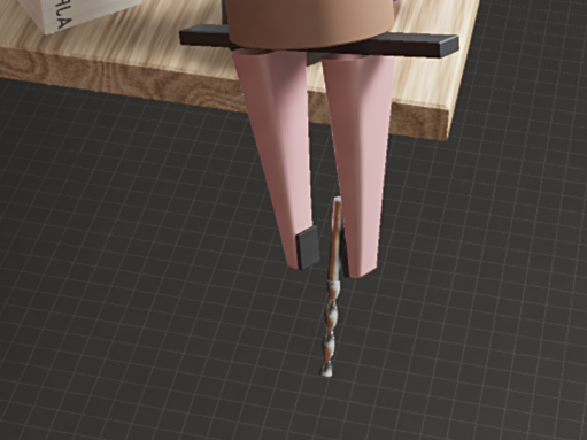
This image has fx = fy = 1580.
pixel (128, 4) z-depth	1.08 meters.
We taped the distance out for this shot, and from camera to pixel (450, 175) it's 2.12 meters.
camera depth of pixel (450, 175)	2.12 meters.
